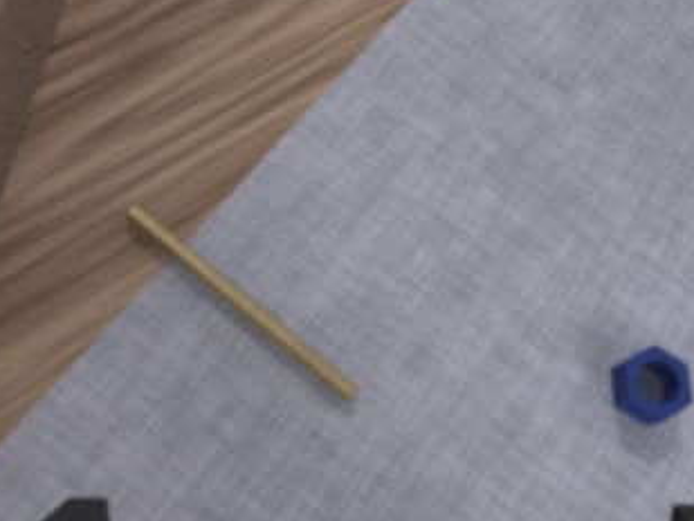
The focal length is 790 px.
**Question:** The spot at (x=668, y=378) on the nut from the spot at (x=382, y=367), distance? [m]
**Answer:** 0.07 m

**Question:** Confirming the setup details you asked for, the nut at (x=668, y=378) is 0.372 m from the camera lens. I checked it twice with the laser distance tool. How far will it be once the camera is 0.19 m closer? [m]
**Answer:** 0.182 m

